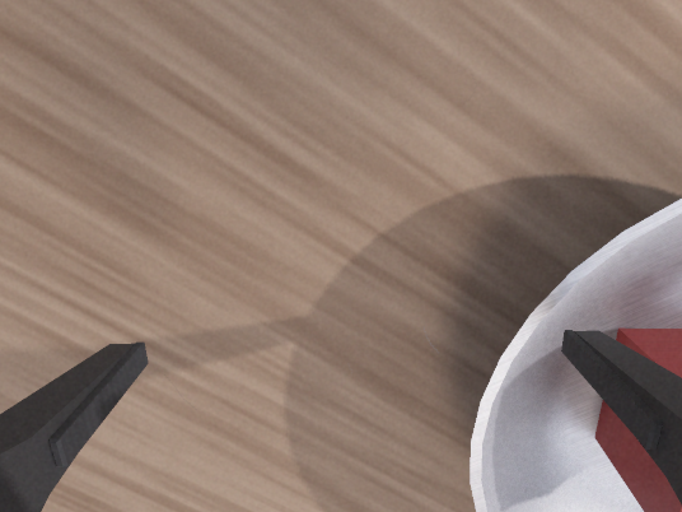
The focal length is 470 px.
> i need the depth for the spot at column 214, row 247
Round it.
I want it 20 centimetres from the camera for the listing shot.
I'd say 14 centimetres.
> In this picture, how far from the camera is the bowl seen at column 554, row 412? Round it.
Approximately 14 centimetres.
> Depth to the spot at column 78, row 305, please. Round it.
It's about 14 centimetres away.
